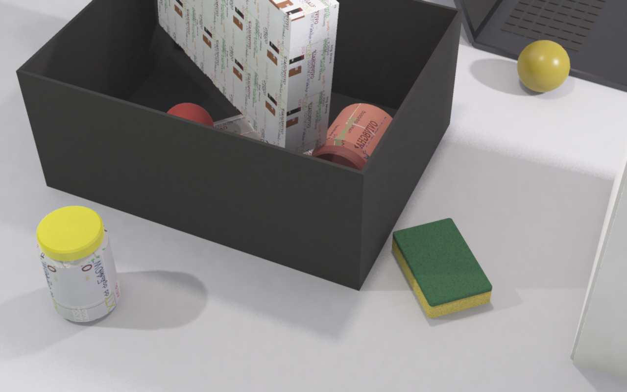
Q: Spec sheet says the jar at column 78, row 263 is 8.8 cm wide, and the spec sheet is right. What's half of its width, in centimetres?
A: 4.4 cm
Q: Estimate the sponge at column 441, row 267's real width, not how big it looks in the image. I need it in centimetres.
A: 9.7 cm
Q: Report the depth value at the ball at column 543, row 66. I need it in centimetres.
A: 163.1 cm
